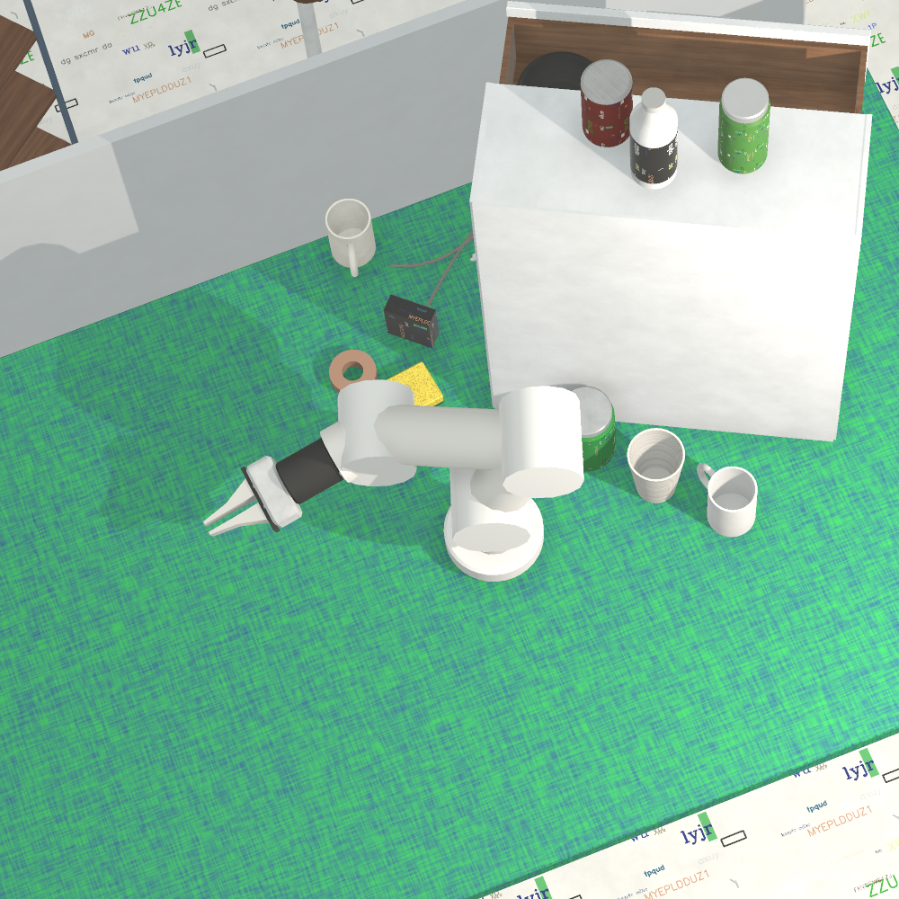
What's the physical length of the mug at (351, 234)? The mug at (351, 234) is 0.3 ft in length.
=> 0.3 ft
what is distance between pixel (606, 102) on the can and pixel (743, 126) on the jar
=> 0.5 ft
